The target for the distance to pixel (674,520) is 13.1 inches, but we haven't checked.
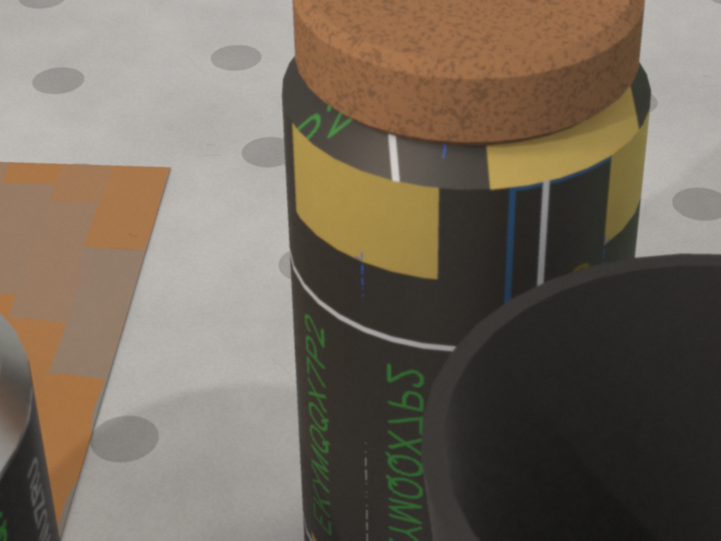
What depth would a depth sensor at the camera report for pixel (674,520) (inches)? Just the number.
11
